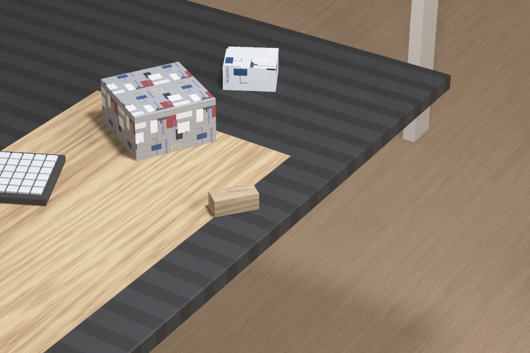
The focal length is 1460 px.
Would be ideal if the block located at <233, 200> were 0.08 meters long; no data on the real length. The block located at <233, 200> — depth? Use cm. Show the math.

Actual size ≈ 7.6 cm
Endpoints: (208, 204), (259, 195)
Size in the image = √((259 − 208)² + (204 − 195)²) = 52 px
Depth = focal length × actual size / size in the image = 1460 × 7.6 / 52 = 213.4 cm
